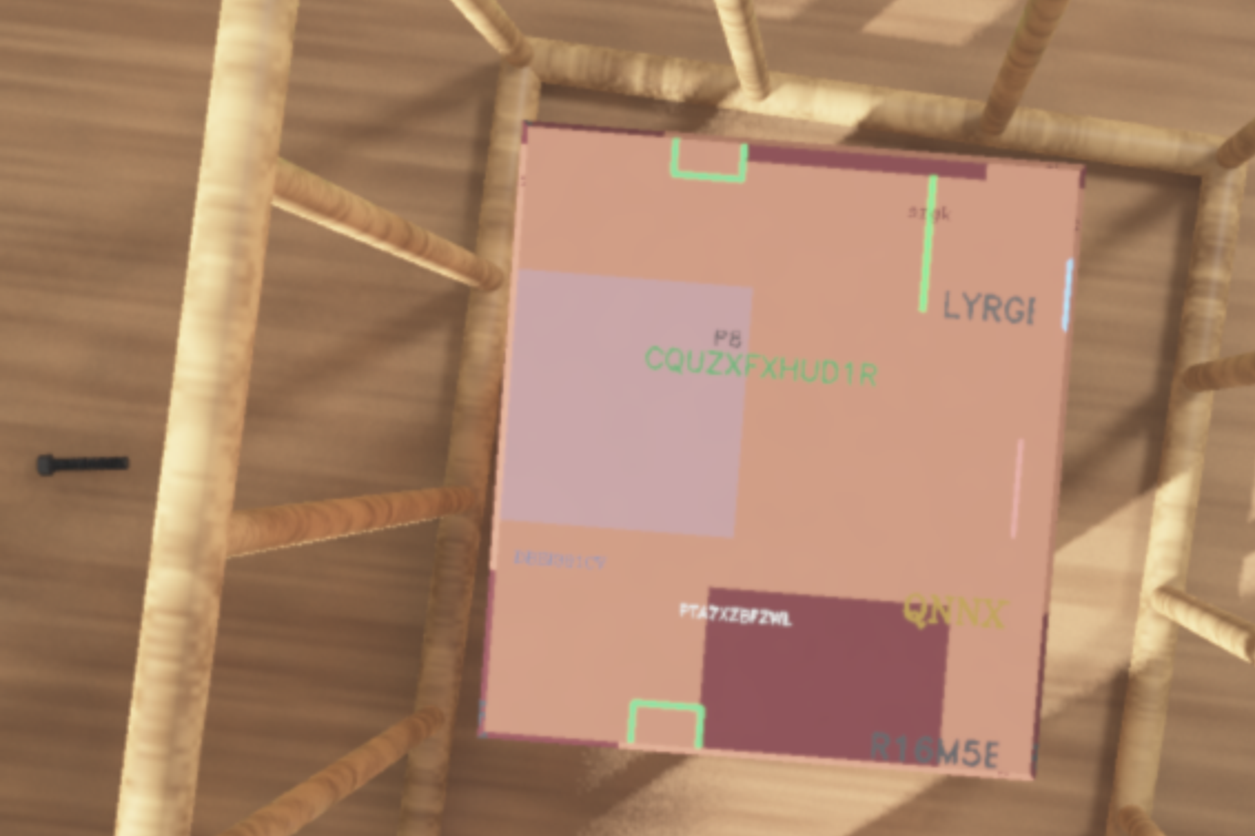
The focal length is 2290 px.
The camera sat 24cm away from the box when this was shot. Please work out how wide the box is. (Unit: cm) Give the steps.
Distance from the camera: about 24.0 cm (your figure)
Edge pixels: (502, 428), (1061, 473)
Size in pixels = sqrt((1061 - 502)^2 + (473 - 428)^2) = 561 px
True size = distance from the camera * size in pixels / focal length = 24.0 * 561 / 2290 = 5.9 cm
